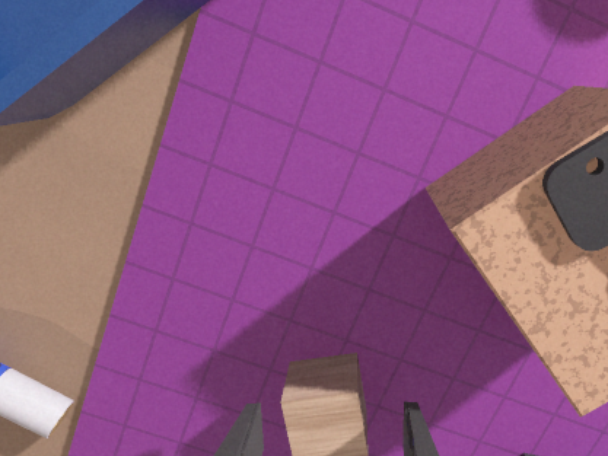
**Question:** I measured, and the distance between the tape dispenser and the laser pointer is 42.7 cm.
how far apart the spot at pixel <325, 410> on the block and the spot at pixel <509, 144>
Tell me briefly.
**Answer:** About 9.8 cm, straight-line.

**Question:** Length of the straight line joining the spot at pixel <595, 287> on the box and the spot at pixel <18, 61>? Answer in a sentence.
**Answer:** It's about 17 cm.

